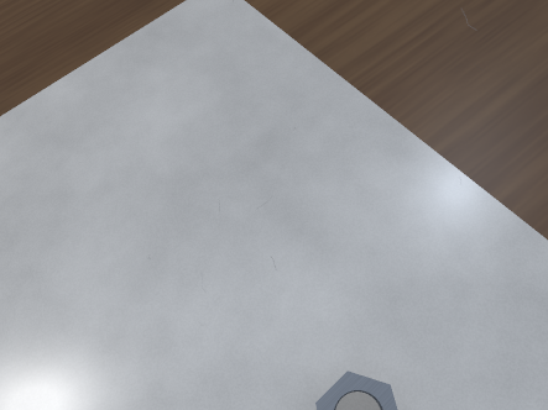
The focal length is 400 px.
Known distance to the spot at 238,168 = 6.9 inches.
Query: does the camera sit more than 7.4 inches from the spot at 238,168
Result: No
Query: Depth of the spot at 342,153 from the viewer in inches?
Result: 6.7 inches
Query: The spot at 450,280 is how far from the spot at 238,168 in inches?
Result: 3.8 inches
